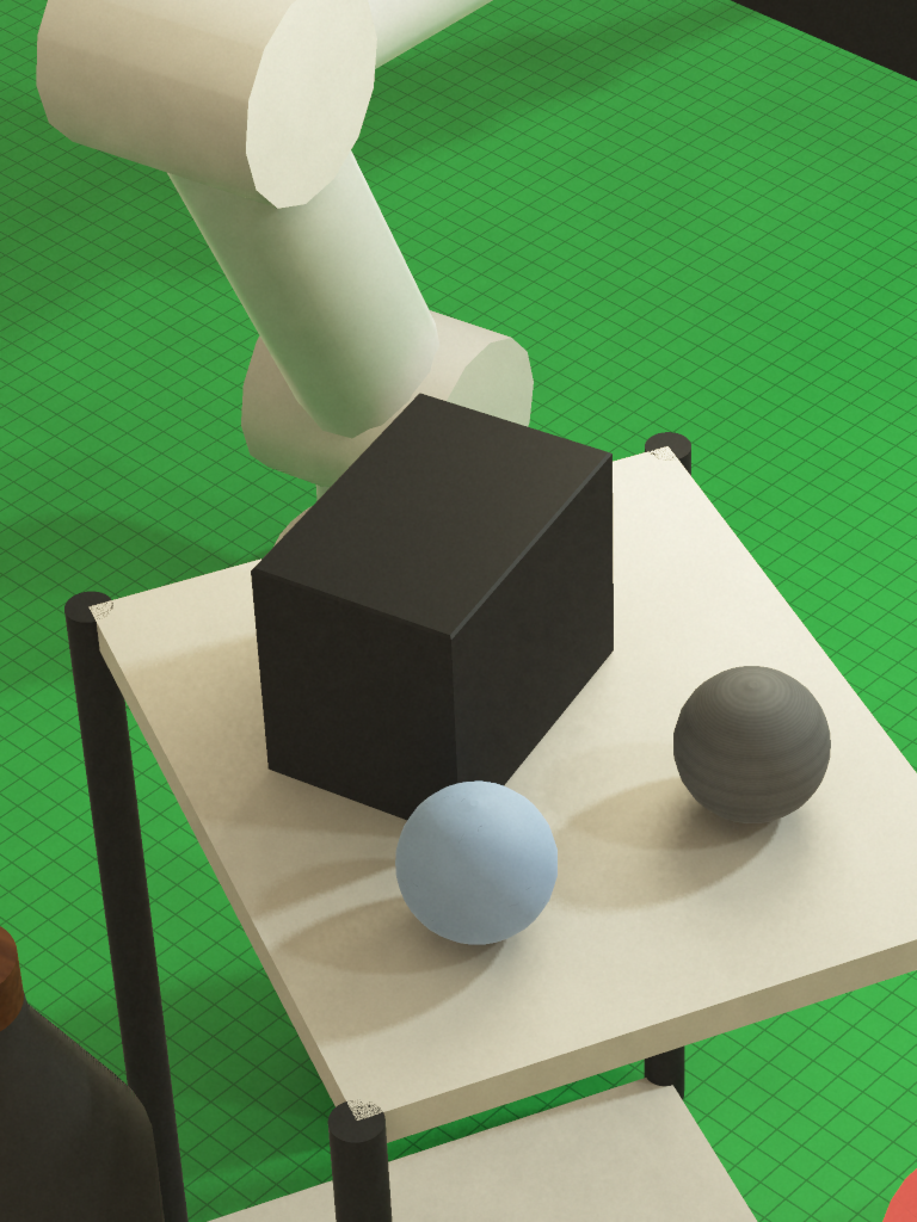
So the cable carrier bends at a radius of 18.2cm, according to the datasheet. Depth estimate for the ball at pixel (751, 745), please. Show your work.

Actual size ≈ 4.2 cm
Edge pixels: (674, 744), (830, 744)
Size in the image = 830 - 674 = 156 px
Focal length ≈ 3620 px
Depth = focal length · actual size / size in the image = 3620 · 4.2 / 156 = 97.5 cm
